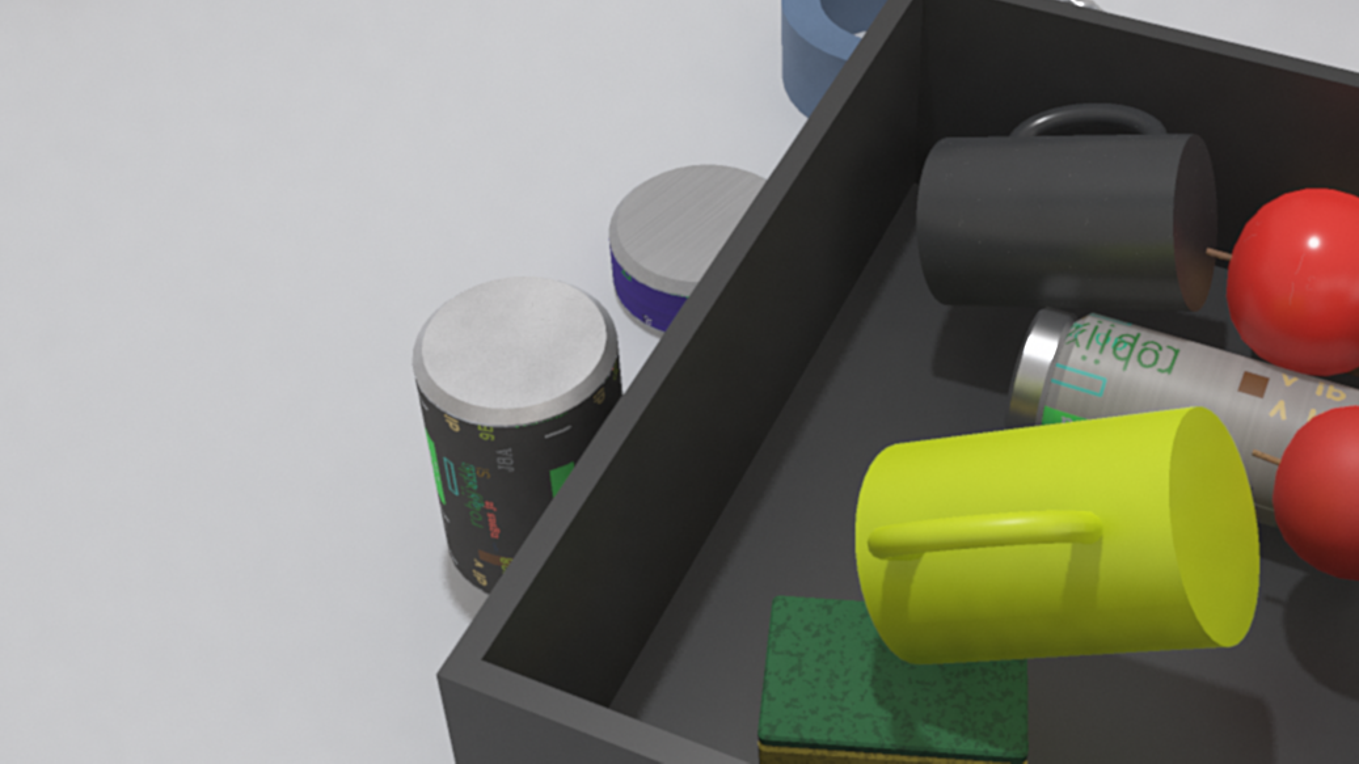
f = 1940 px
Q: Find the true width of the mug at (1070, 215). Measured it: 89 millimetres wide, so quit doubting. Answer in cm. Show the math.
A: Physical size = 8.9 cm (given)
Answer: 8.9 cm
